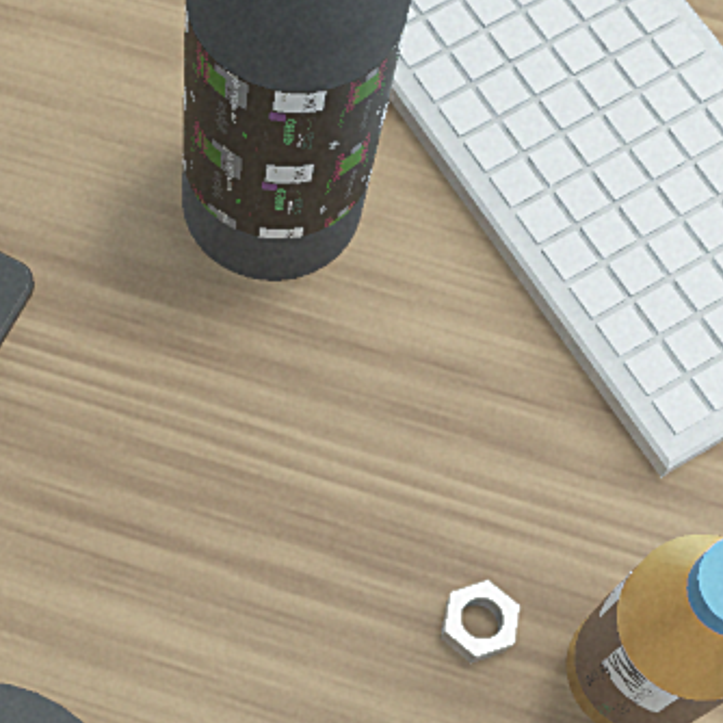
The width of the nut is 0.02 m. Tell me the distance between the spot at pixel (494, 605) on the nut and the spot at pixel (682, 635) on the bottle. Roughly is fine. 0.08 m
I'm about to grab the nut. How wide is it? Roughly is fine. 0.02 m
